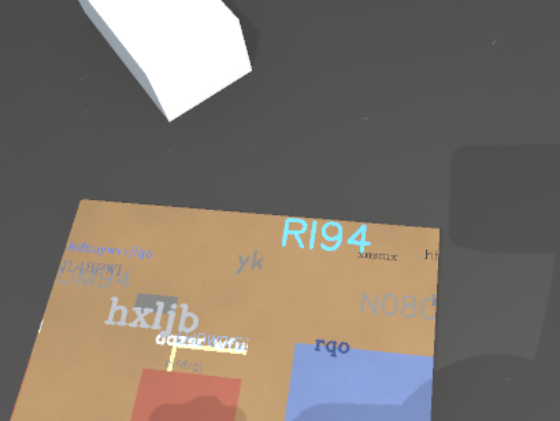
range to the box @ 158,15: 32.6 cm
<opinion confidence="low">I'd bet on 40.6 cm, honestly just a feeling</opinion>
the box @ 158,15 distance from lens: 32.6 cm
